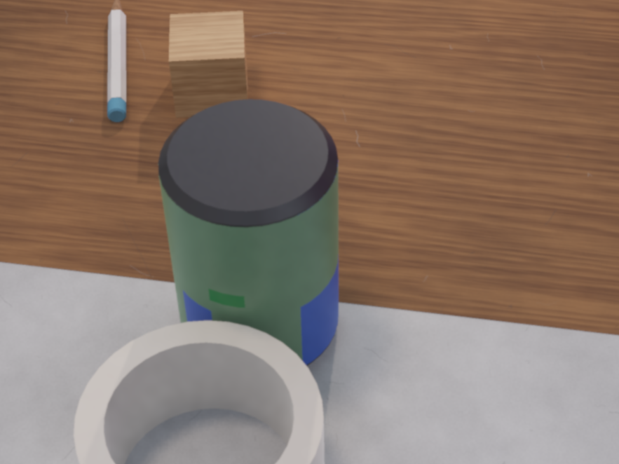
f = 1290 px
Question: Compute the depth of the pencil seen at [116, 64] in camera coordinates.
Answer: roughly 724 millimeters

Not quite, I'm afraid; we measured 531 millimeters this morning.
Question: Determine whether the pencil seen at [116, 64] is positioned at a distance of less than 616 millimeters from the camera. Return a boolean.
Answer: true

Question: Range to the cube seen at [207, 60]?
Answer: roughly 498 millimeters

